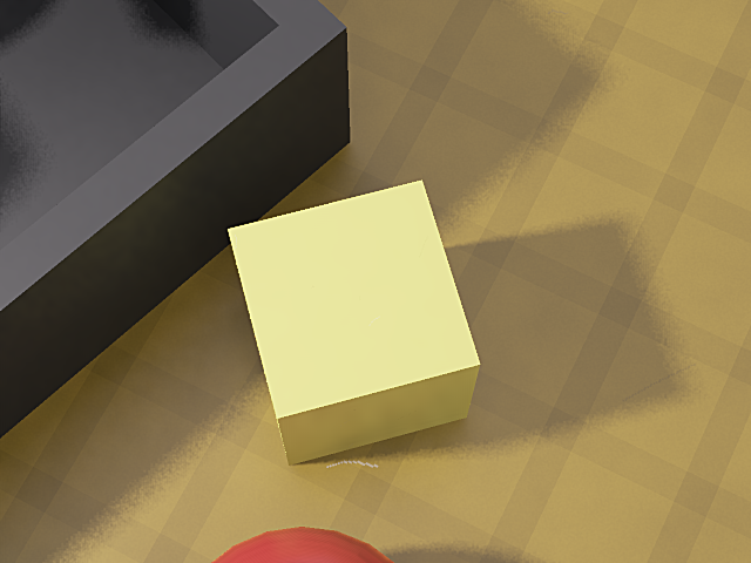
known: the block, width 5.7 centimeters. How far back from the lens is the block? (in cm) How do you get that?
Real size: about 5.7 cm (your figure)
Edge pixels: (259, 347), (458, 295)
Size in pixels = sqrt((458 - 259)^2 + (347 - 295)^2) = 206 px
Focal length: about 1390 px
Distance from the camera = focal length * real size / size in pixels = 1390 * 5.7 / 206 = 38.5 cm
